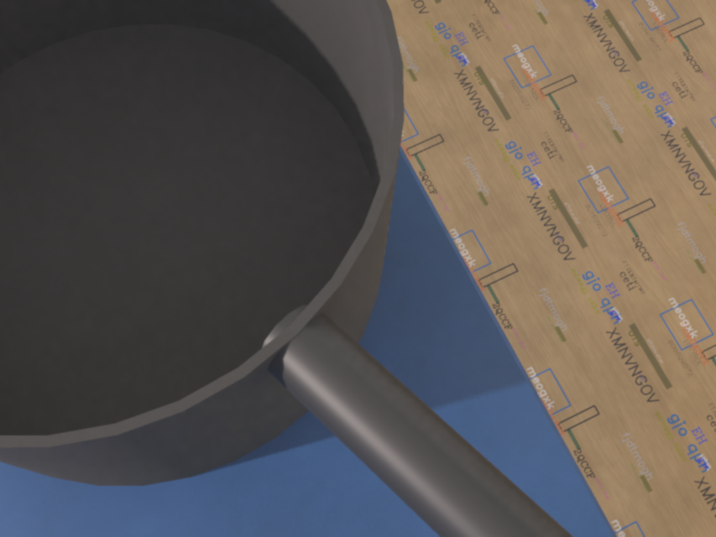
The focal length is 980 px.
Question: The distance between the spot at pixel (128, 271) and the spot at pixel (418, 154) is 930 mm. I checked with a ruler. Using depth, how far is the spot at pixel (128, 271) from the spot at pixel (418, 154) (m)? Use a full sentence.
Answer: The 3D distance between the spot at pixel (128, 271) and the spot at pixel (418, 154) comes to 0.93 metres.

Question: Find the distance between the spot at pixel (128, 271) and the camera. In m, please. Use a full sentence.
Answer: The spot at pixel (128, 271) is at a depth of 0.468 metres.

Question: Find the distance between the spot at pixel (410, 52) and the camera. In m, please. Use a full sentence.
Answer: The distance between the lens and the spot at pixel (410, 52) is 1.416 metres.

